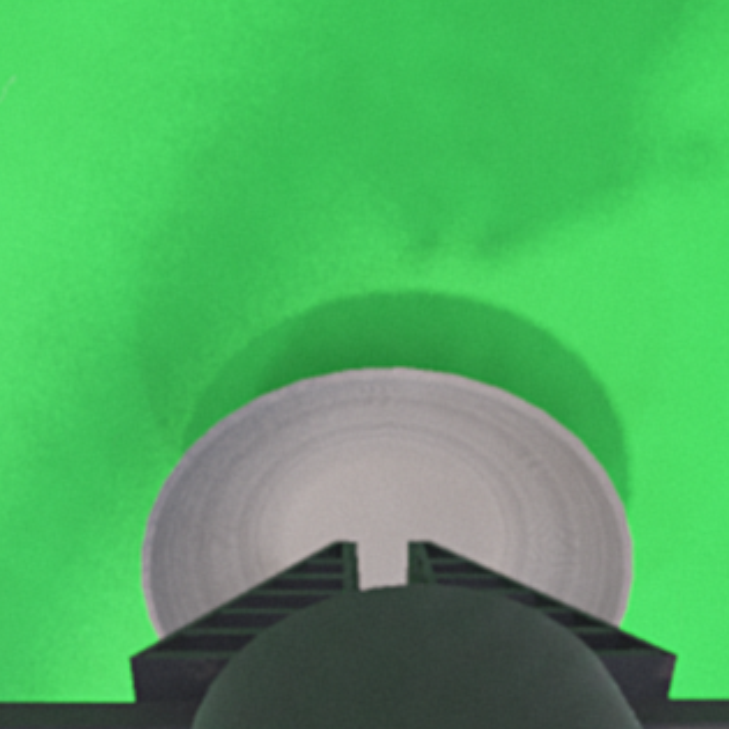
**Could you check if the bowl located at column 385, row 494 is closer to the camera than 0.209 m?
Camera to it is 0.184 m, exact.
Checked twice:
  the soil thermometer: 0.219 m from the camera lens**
Yes.

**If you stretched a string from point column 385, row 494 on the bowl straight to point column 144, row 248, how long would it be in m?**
0.087 m.

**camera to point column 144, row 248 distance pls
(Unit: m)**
0.165 m.

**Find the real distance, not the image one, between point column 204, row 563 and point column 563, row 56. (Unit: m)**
0.147 m.

